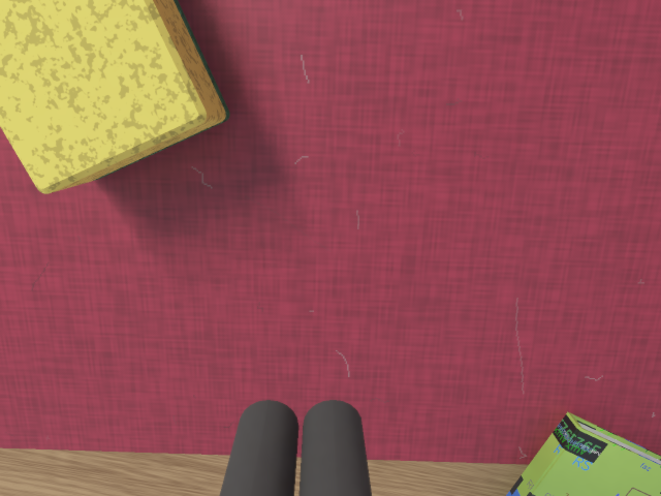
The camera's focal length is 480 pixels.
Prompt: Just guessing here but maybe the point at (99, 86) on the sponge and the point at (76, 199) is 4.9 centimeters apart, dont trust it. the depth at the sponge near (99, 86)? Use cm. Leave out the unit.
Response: 15

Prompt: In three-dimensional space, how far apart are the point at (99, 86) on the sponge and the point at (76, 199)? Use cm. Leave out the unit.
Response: 6.6

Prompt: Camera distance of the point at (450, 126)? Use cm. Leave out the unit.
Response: 18.9

